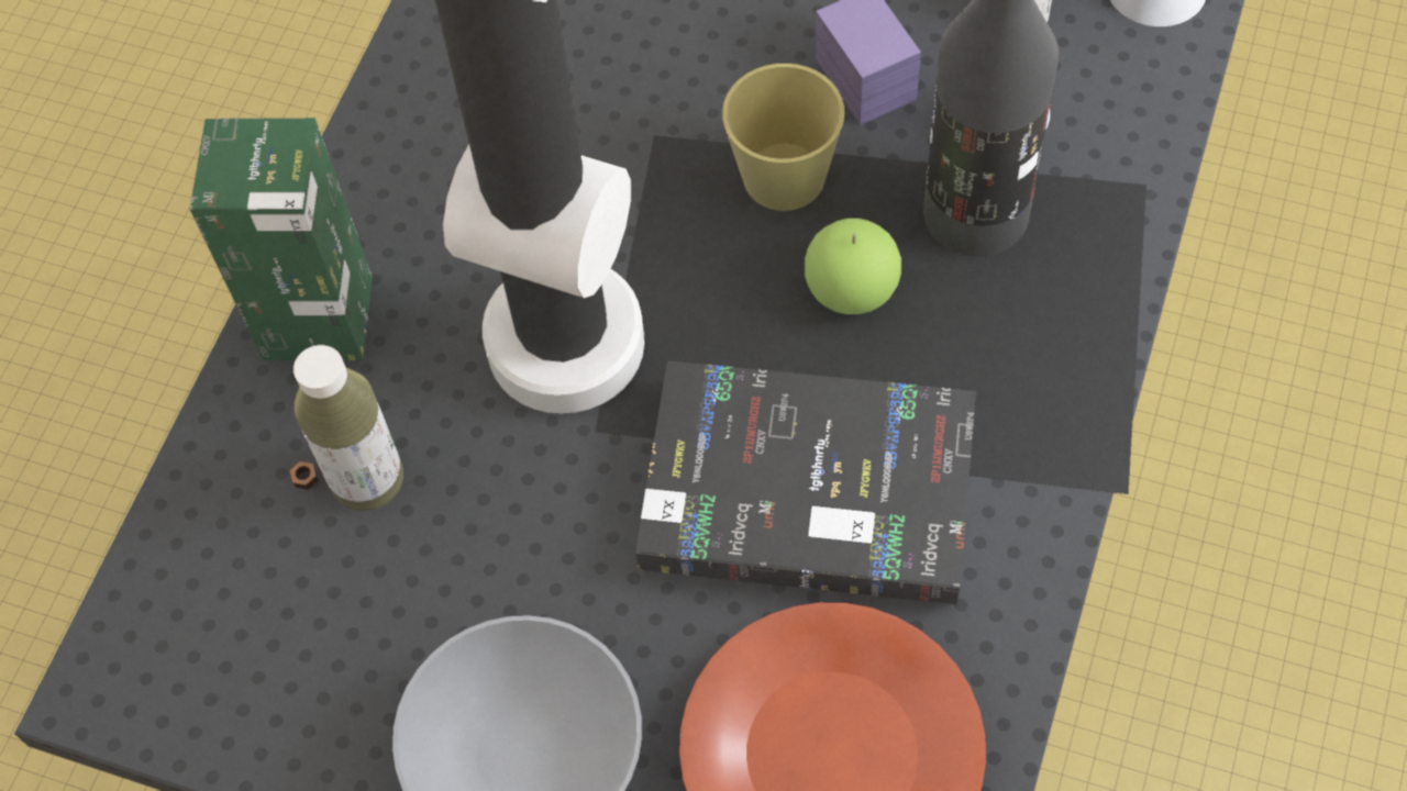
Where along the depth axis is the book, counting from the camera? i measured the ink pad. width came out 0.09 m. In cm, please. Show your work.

True size ≈ 14.8 cm
Edges: (795, 587), (818, 376)
Size in pixels = √((818 − 795)² + (587 − 376)²) = 212 px
Focal length ≈ 1990 px
Depth = focal length × true size ÷ size in pixels = 1990 × 14.8 ÷ 212 = 138.9 cm
